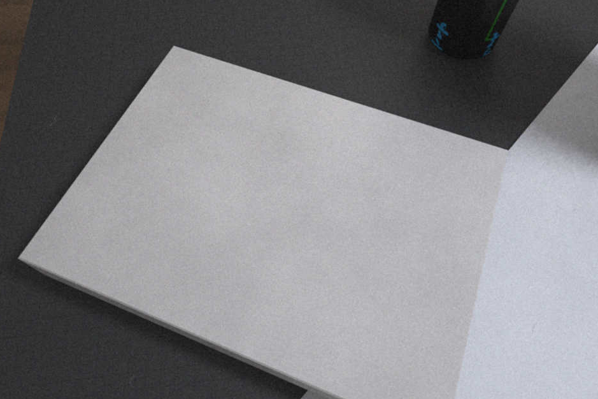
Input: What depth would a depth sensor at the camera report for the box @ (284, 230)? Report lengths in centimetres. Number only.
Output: 23.8
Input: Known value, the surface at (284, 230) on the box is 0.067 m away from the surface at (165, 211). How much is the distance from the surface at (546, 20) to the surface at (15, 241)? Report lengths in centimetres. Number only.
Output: 42.7
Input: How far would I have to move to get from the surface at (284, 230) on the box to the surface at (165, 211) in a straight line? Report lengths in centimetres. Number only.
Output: 6.7
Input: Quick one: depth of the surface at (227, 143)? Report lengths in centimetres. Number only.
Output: 26.4
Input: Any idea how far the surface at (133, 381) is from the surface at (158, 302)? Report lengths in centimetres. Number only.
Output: 5
